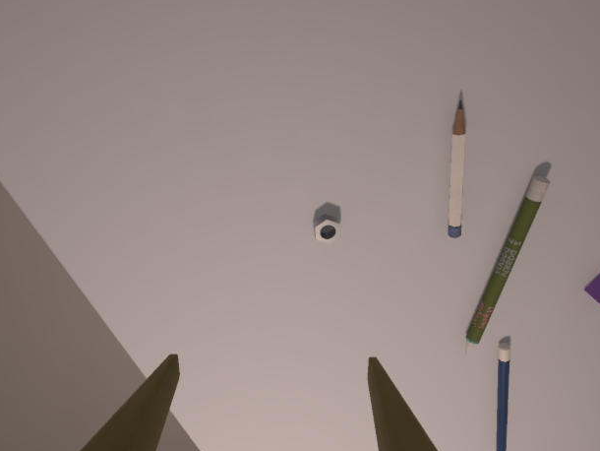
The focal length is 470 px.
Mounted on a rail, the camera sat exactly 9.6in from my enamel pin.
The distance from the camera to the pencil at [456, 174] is 11.5in.
